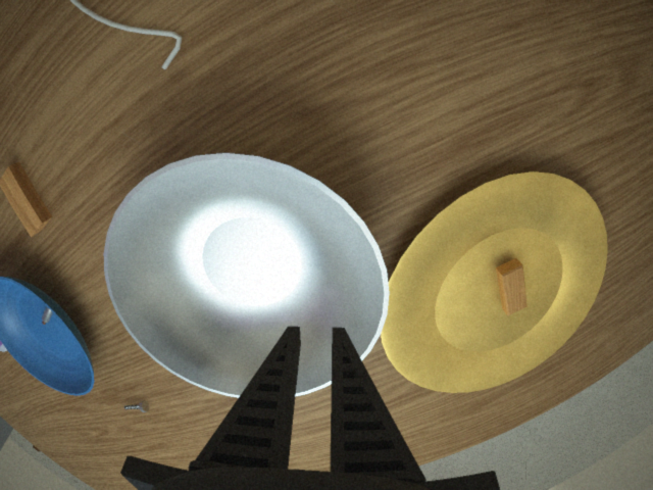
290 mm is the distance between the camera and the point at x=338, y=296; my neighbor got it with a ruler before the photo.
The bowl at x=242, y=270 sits 296 mm from the camera.
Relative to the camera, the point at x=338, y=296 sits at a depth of 290 mm.
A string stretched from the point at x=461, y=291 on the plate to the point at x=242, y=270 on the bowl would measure 216 mm.
